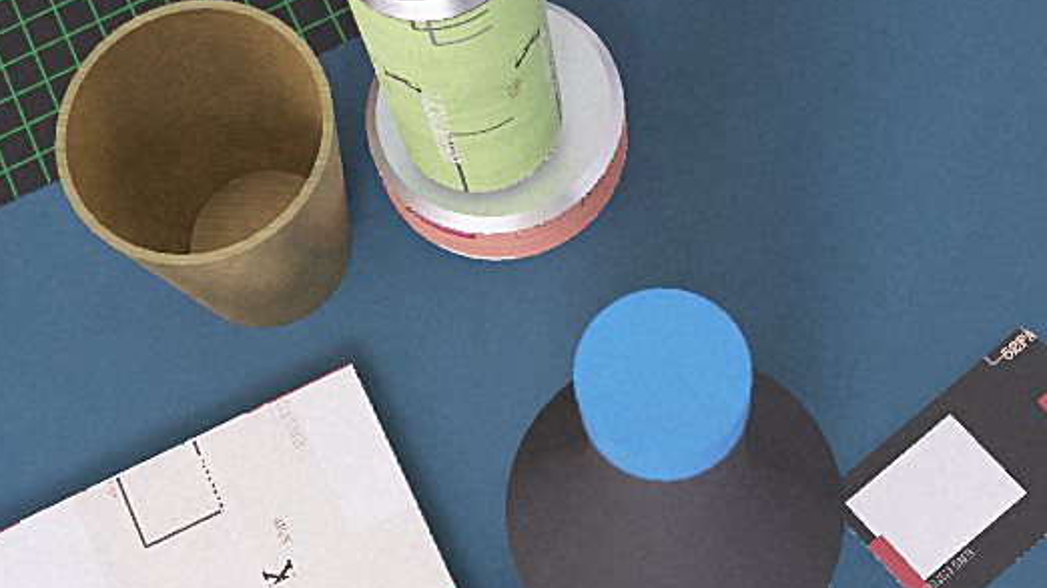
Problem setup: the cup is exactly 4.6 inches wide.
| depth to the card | 27.1 inches. |
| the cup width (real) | 4.6 inches. |
